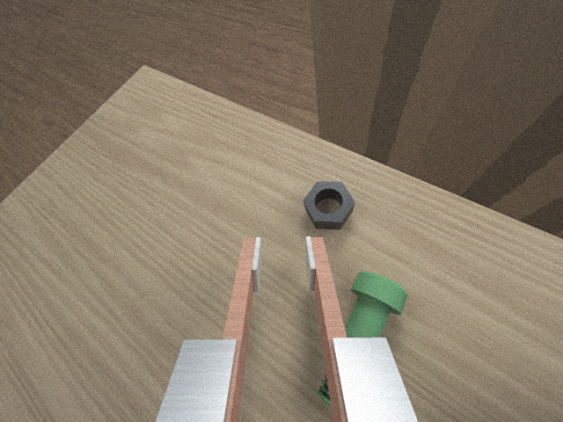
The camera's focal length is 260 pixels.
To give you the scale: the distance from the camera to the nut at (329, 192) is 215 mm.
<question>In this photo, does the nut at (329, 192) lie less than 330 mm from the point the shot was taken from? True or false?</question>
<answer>true</answer>
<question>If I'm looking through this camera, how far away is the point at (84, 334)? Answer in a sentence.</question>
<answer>The camera is 214 mm from the point at (84, 334).</answer>
